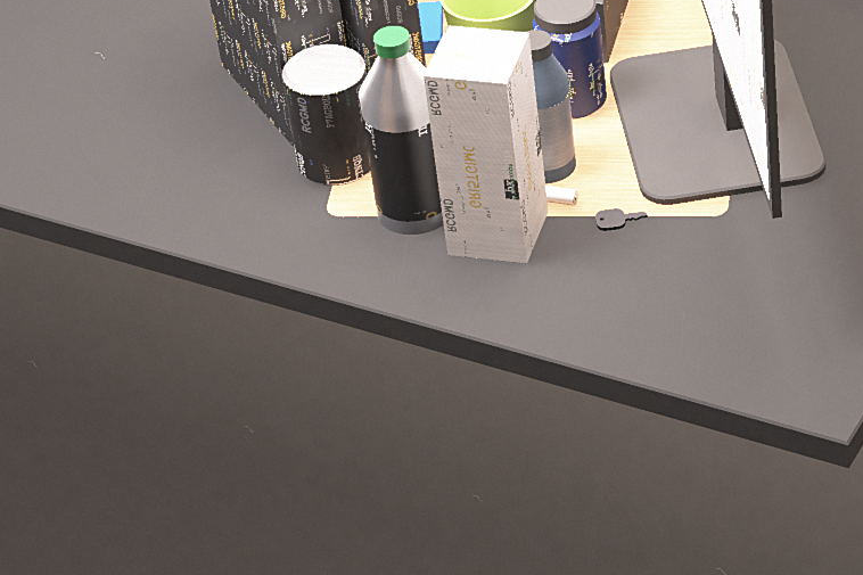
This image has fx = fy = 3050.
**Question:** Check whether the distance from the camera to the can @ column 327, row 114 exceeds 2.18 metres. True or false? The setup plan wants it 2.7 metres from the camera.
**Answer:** True

